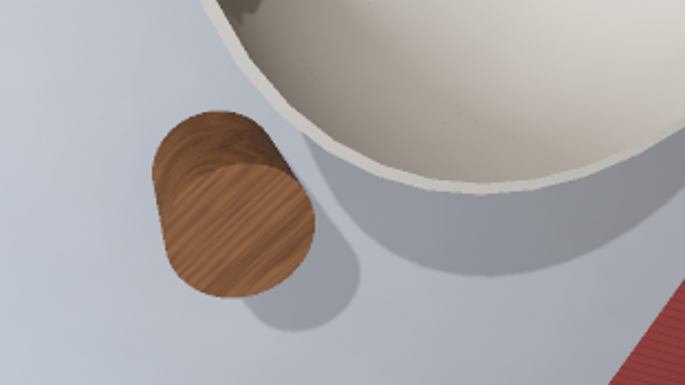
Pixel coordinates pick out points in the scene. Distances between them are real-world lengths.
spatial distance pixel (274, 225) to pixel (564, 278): 155mm.
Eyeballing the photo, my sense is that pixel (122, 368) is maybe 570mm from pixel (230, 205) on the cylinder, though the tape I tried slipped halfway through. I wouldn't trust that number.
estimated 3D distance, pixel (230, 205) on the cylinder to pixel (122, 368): 102mm.
